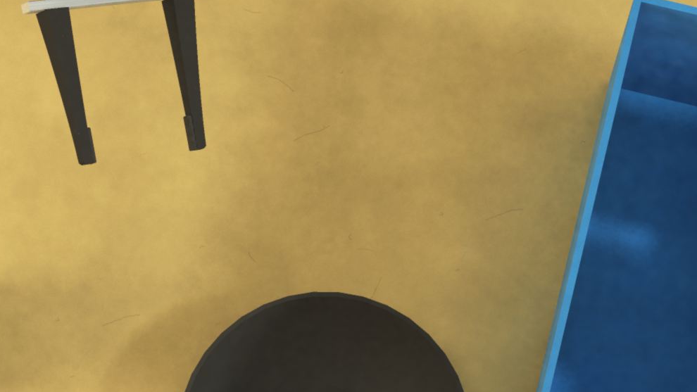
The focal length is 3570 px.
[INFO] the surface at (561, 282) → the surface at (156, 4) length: 1.1 ft.
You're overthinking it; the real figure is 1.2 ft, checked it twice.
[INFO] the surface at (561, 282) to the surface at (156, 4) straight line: 1.2 ft.
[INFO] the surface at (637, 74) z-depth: 8.5 ft.
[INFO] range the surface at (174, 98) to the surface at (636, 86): 1.1 ft.
